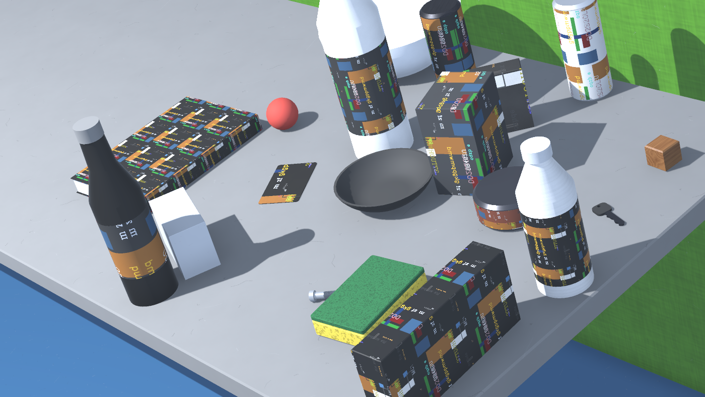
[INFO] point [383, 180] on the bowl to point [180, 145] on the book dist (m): 0.31
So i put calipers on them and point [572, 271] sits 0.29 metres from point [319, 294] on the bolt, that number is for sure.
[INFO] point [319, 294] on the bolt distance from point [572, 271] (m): 0.29
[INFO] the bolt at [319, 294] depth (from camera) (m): 1.65
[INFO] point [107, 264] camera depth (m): 1.83
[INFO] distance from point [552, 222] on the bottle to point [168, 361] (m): 1.34
